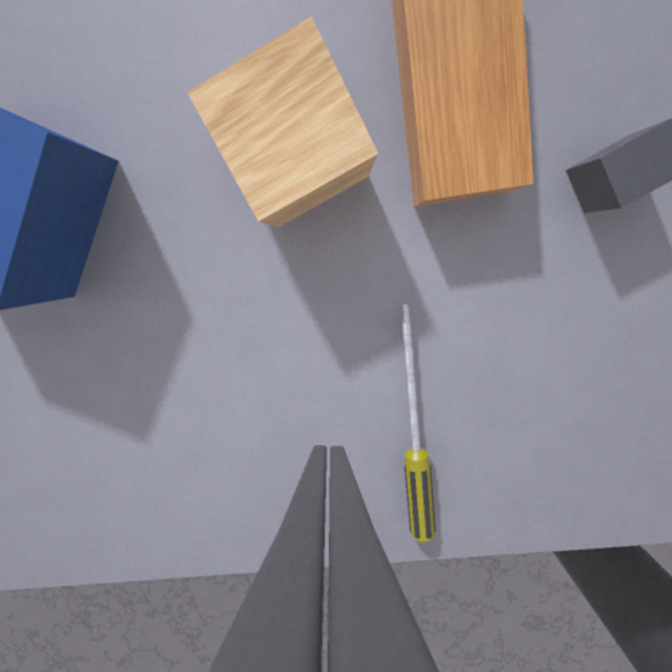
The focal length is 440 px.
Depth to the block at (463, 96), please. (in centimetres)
18.9 cm
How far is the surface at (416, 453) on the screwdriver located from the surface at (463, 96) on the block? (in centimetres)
17.6 cm
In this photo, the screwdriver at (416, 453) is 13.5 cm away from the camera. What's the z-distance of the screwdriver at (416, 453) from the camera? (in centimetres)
13.5 cm
